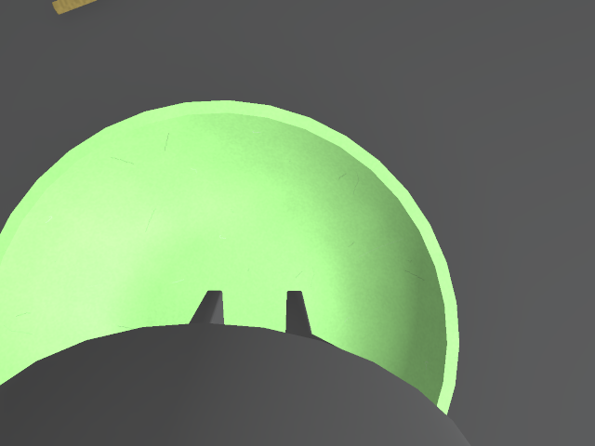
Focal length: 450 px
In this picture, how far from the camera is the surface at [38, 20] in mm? 132
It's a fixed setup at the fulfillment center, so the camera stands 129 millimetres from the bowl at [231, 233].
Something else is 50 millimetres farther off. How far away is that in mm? 179
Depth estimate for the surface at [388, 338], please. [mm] 122
